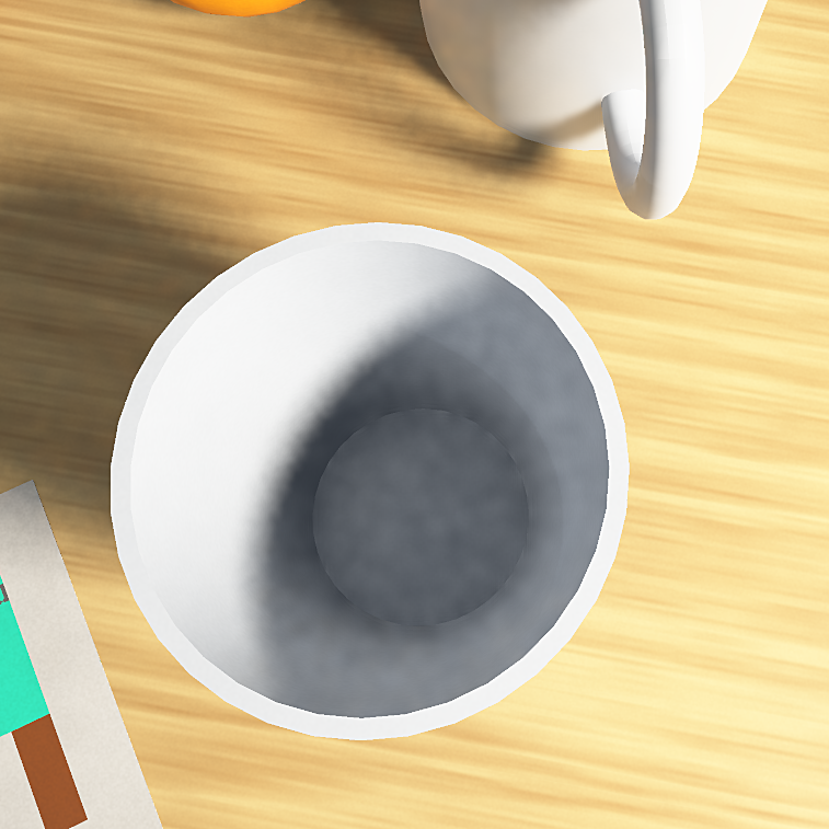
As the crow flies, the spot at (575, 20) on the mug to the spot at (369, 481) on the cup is 10.9 centimetres.
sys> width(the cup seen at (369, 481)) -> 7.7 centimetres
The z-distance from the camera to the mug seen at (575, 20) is 20.6 centimetres.
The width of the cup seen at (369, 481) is 7.7 centimetres.
